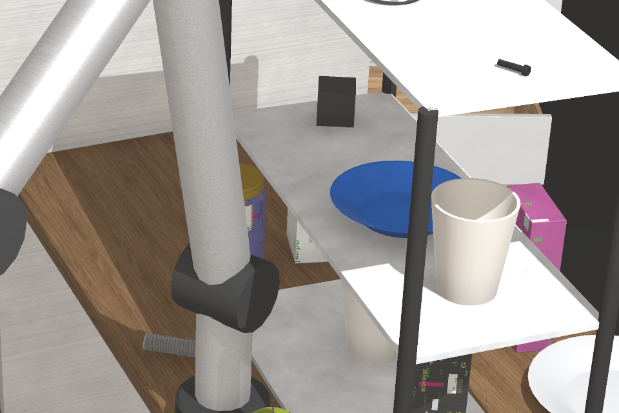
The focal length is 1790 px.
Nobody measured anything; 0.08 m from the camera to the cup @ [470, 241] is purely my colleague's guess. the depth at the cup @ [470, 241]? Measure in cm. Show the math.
Real span ~ 7.0 cm
Opposite edges: (434, 241), (510, 241)
Span in pixels = 510 - 434 = 76 px
Depth = focal length * real span / span in pixels = 1790 * 7.0 / 76 = 164.9 cm
